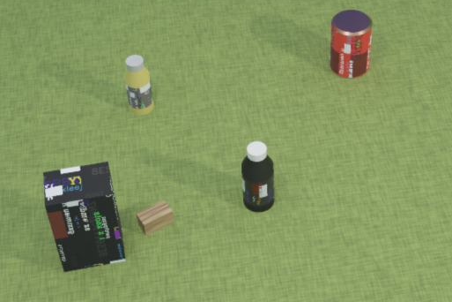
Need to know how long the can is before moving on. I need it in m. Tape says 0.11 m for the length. 0.11 m
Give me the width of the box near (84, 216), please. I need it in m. 0.08 m
